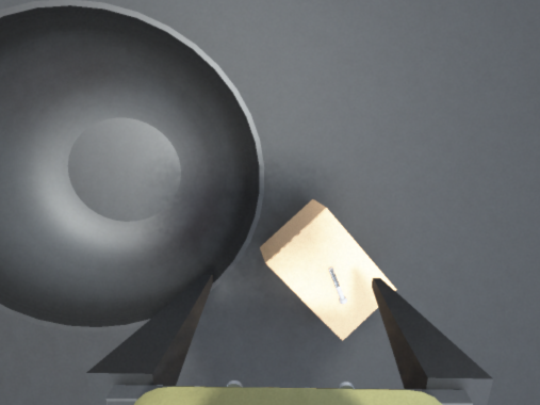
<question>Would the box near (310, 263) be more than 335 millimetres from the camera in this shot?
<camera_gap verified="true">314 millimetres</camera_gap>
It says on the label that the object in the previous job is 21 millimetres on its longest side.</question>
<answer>no</answer>
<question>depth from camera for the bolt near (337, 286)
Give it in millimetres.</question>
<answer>316 millimetres</answer>
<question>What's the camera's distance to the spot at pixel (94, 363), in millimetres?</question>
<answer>352 millimetres</answer>
